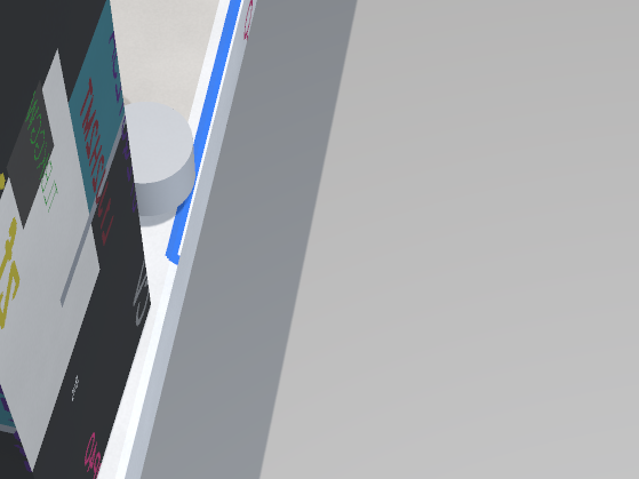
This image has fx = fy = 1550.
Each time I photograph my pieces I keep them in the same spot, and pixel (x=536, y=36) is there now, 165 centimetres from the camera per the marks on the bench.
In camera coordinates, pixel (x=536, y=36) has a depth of 165 centimetres.
